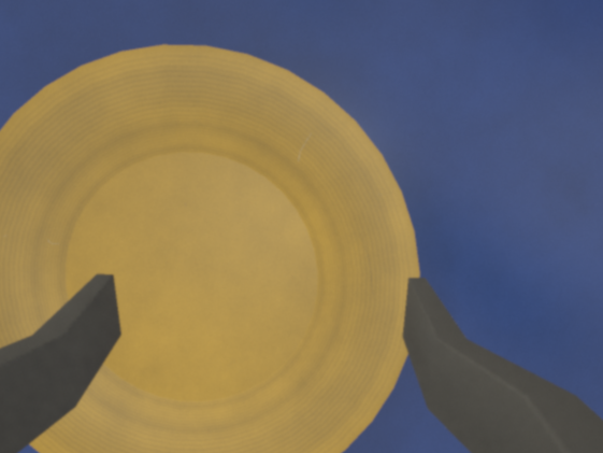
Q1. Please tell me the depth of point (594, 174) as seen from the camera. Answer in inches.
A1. 8.2in.

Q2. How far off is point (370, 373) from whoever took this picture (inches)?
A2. 8.2in.

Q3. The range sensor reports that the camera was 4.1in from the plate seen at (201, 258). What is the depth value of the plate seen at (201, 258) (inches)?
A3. 4.1in.

